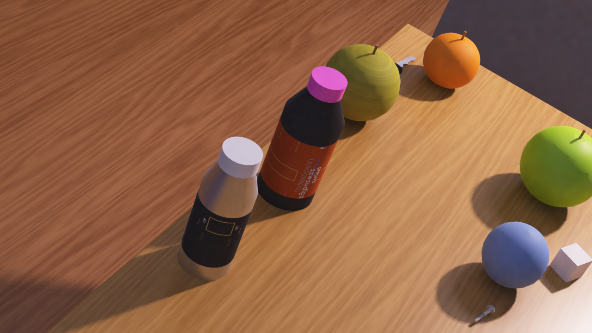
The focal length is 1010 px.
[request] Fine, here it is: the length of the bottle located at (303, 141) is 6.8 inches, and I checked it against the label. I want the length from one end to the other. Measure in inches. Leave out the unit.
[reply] 6.8
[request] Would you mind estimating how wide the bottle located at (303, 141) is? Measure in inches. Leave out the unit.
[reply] 2.6
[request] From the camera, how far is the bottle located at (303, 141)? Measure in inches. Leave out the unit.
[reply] 42.1
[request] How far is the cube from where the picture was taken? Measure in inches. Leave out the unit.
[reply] 46.3
